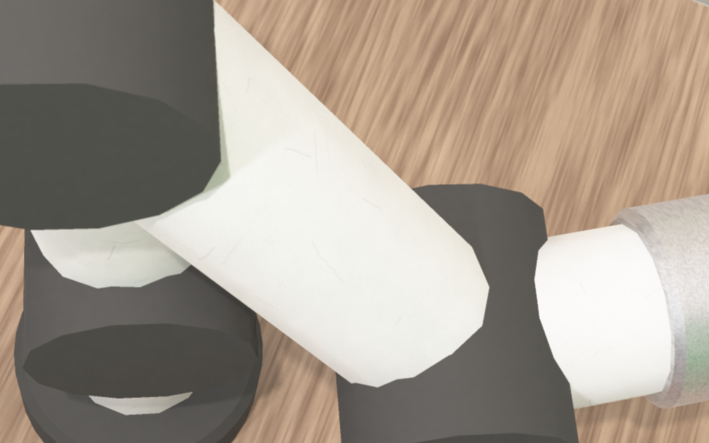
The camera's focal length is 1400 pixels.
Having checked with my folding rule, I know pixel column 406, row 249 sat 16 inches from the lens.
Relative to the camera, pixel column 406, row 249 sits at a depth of 16 inches.
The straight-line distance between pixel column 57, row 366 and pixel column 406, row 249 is 5 inches.
